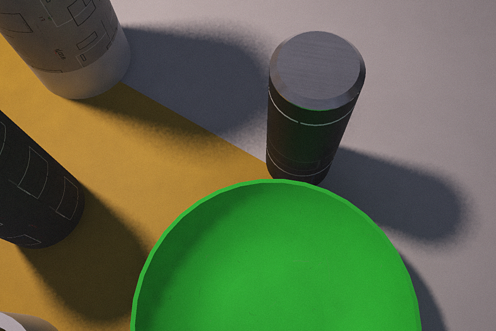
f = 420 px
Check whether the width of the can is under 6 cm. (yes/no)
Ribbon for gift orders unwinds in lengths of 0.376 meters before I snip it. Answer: Yes
